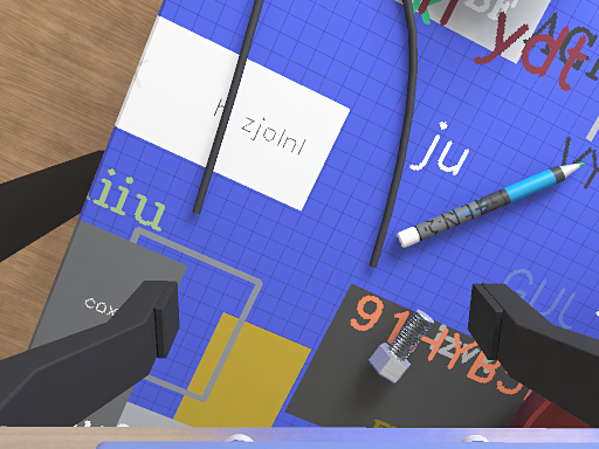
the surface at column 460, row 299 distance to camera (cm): 31
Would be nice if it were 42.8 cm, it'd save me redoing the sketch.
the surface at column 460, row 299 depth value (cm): 31
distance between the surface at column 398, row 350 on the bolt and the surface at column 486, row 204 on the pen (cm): 9.2
